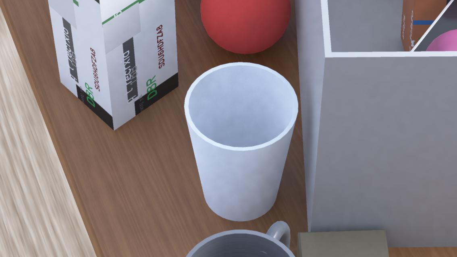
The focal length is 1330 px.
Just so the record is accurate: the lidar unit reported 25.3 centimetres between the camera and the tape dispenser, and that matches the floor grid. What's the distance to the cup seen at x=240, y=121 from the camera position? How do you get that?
True span ≈ 7.7 cm
Opposite edges: (193, 152), (293, 129)
Span in pixels = √((293 - 193)² + (152 - 129)²) = 103 px
Depth = focal length · true span / span in pixels = 1330 · 7.7 / 103 = 99.4 cm
